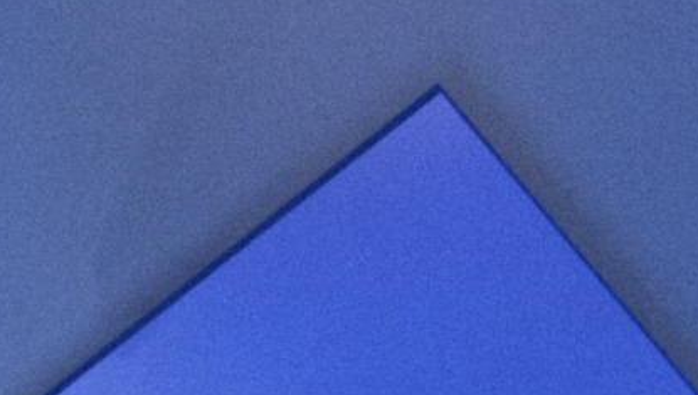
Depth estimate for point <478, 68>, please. 5.5 in
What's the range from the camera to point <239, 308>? 5.8 in
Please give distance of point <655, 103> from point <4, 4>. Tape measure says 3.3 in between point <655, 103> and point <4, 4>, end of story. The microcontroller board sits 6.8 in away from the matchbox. 3.3 in
